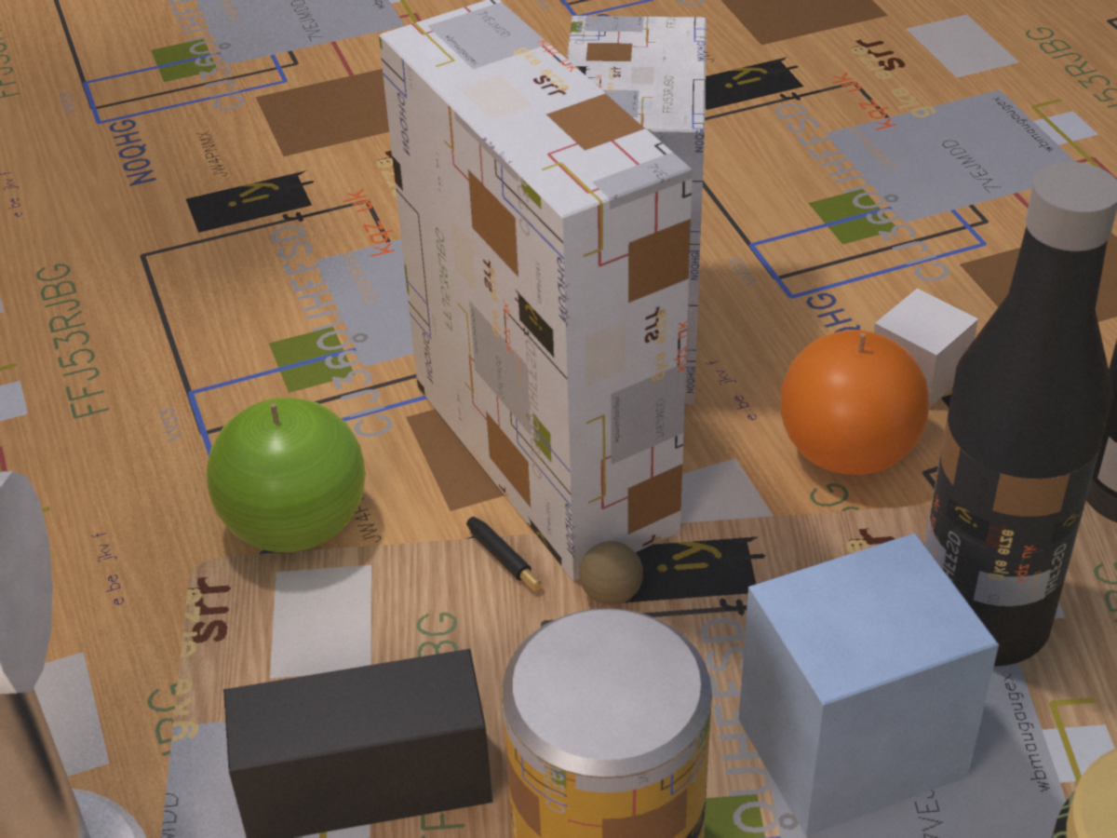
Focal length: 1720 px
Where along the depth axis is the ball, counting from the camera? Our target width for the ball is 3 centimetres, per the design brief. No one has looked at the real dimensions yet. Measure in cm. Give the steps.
Actual span ≈ 2.8 cm
Endpoints: (588, 550), (633, 595)
Span in the image = sqrt((633 - 588)^2 + (595 - 550)^2) = 64 px
Depth = focal length * actual span / span in the image = 1720 * 2.8 / 64 = 75.2 cm
